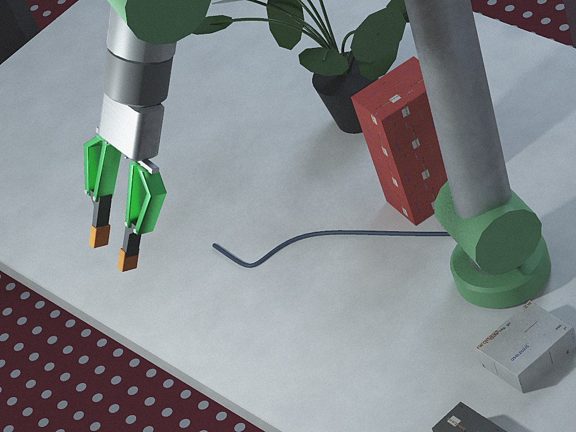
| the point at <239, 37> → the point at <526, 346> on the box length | 80 centimetres |
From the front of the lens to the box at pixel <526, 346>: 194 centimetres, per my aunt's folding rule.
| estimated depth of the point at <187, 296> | 218 centimetres |
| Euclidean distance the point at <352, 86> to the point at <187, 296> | 32 centimetres |
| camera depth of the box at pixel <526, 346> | 194 centimetres |
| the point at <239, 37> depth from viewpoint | 250 centimetres |
